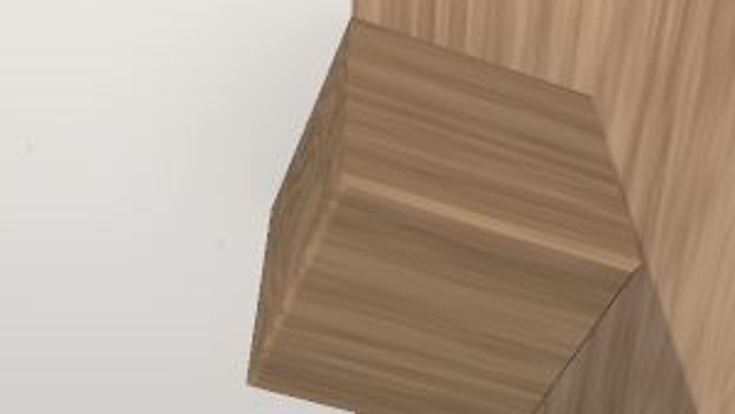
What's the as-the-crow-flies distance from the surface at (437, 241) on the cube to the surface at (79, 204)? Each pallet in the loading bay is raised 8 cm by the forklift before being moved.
9.3 cm
